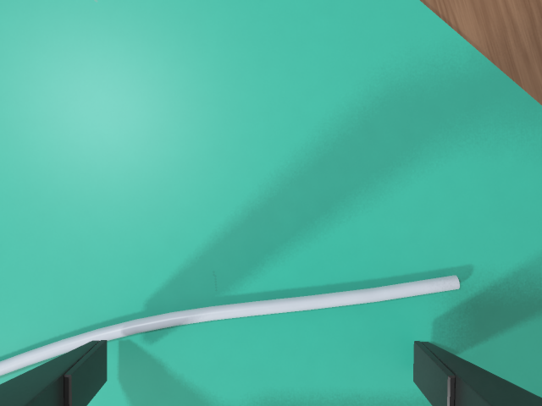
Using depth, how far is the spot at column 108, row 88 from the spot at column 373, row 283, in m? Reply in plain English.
Straight-line distance, the spot at column 108, row 88 to the spot at column 373, row 283: 0.119 m.

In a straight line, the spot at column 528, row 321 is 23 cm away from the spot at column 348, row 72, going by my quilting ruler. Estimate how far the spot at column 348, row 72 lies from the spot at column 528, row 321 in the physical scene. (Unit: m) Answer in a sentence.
In the real scene, the spot at column 528, row 321 and the spot at column 348, row 72 are separated by 0.23 m, point to point.

